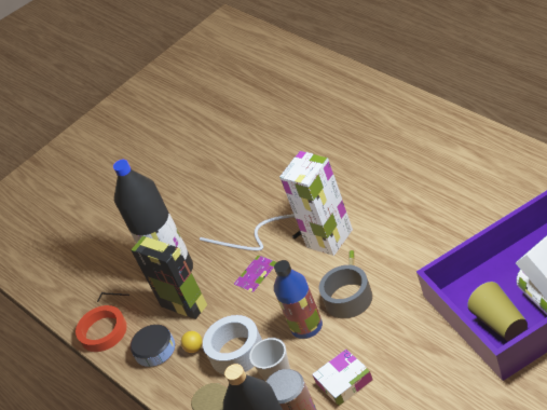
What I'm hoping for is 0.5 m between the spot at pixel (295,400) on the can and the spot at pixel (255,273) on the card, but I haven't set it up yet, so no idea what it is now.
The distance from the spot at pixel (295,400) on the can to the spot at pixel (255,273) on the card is 0.4 m.
